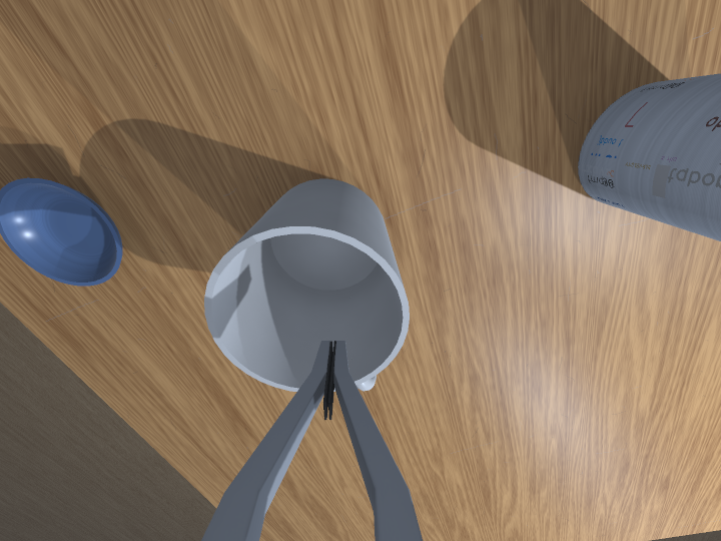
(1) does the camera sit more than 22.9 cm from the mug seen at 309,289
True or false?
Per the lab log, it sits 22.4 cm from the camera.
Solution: false
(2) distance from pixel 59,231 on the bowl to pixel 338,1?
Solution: around 23.5 cm
